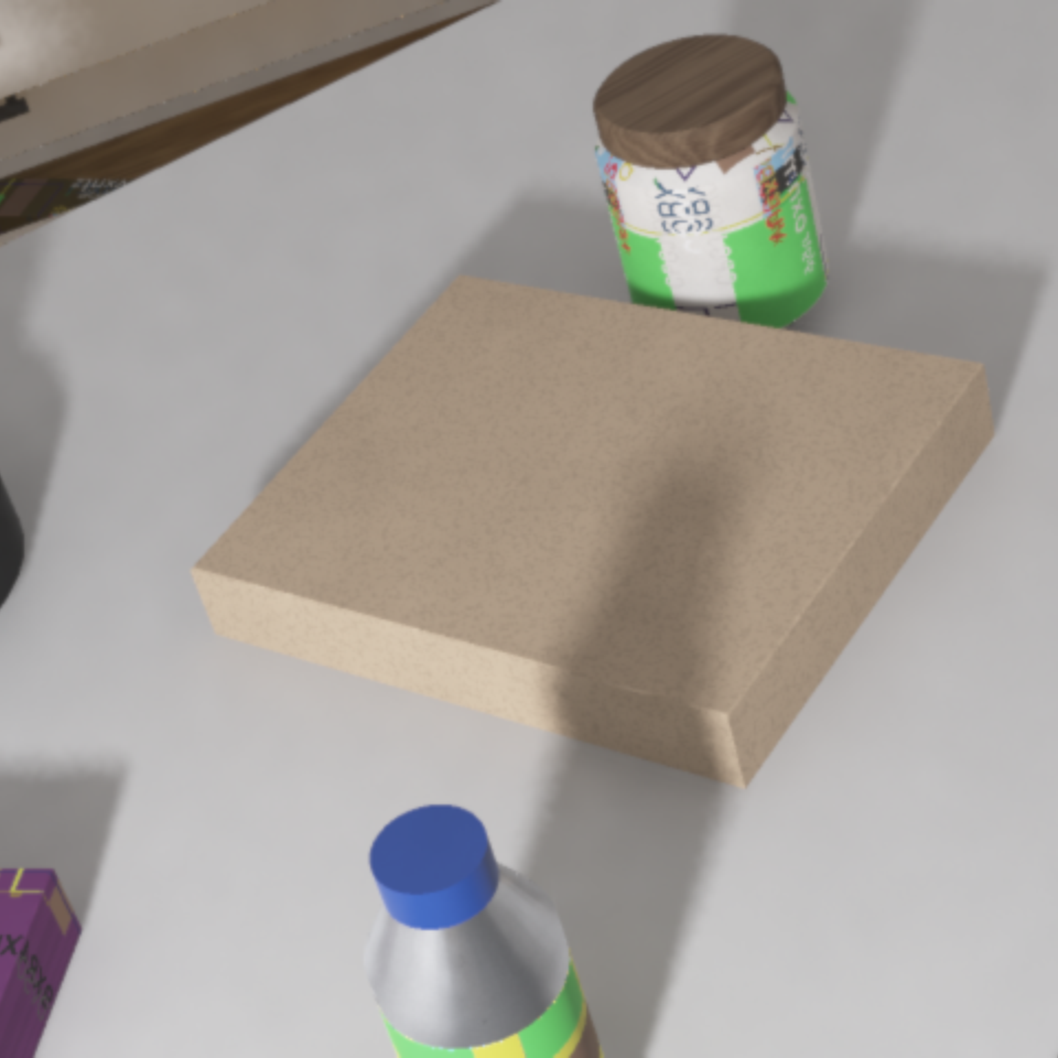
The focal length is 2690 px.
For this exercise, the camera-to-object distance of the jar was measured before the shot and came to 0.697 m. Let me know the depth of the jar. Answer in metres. In camera coordinates, the jar has a depth of 0.697 m.
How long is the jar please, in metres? The overall length of the jar works out to 0.076 m.
